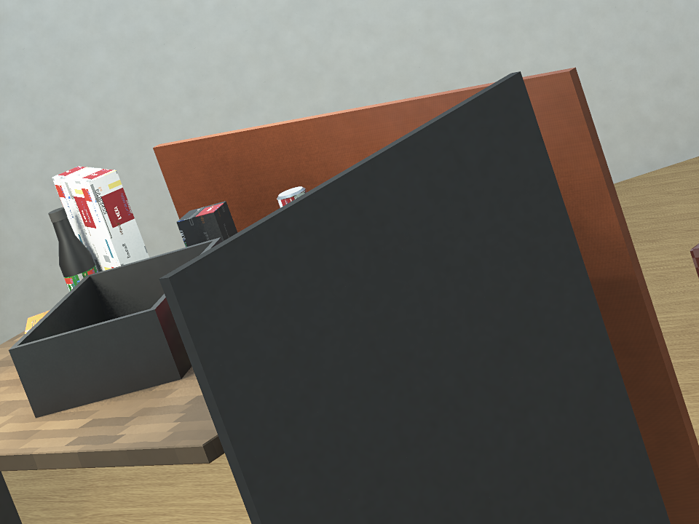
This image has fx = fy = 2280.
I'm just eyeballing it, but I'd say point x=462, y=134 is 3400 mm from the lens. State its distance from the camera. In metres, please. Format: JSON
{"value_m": 3.54}

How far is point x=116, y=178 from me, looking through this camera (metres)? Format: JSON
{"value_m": 3.95}

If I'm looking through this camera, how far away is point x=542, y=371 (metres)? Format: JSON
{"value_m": 3.63}

